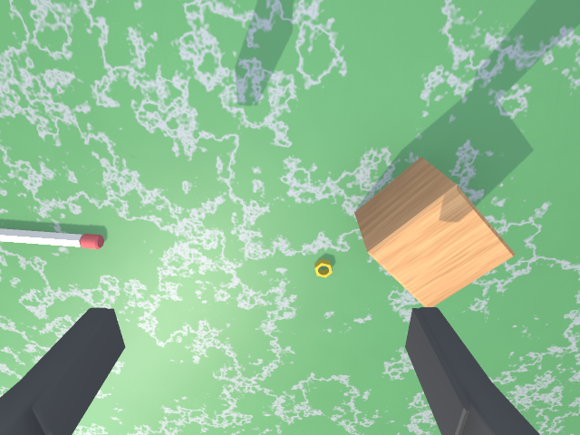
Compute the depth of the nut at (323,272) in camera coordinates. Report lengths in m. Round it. 0.2 meters
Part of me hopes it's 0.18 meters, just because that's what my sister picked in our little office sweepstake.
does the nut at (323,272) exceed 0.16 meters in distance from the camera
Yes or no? yes
